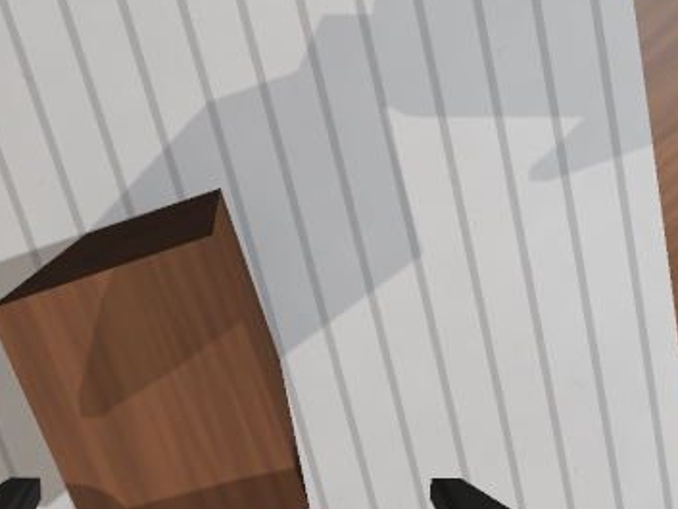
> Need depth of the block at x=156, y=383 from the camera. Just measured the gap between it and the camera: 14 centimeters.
14 centimeters
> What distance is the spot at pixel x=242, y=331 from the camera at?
About 14.1 centimeters
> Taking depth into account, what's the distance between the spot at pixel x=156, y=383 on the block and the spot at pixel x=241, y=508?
About 4.5 centimeters
